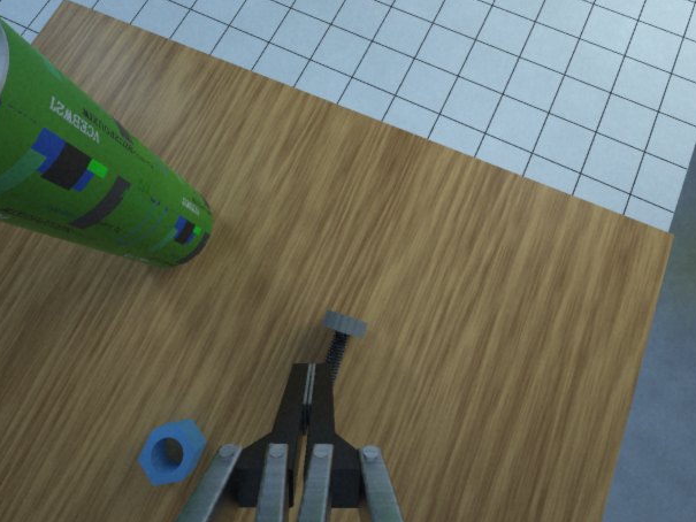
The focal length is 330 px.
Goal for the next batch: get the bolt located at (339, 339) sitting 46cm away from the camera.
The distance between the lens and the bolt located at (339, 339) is 17.6cm.
